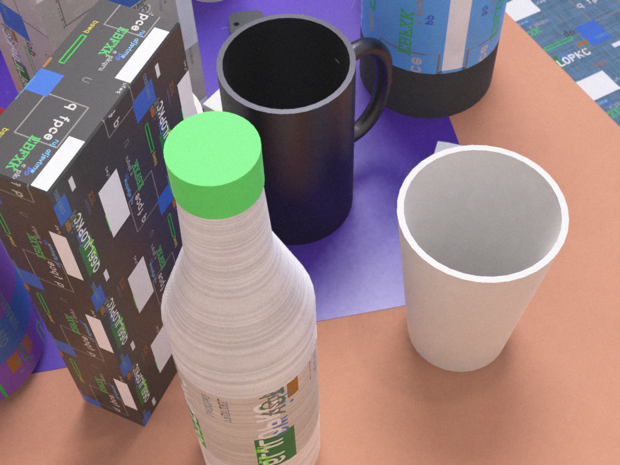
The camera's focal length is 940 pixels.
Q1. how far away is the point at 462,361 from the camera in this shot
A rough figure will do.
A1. ~19 inches

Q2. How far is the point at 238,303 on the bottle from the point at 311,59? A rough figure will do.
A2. ~9 inches

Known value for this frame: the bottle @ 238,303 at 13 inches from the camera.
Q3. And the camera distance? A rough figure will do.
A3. 13 inches

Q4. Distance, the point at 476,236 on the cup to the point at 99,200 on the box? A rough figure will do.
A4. ~8 inches

